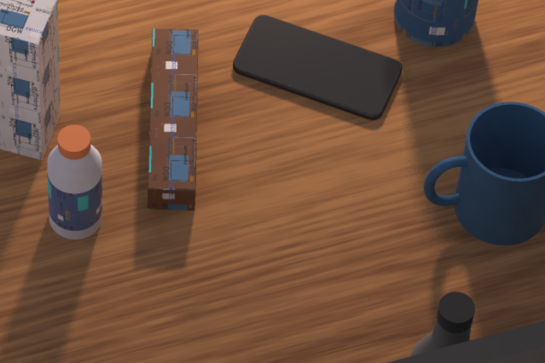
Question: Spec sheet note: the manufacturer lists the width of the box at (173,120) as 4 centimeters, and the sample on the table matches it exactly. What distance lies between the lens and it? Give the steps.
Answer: True span ≈ 4.0 cm (given)
Edge pixels: (150, 119), (196, 119)
Apparent span = 196 - 150 = 46 px
Focal length ≈ 2630 px
Depth = focal length * true span / apparent span = 2630 * 4.0 / 46 = 228.7 cm
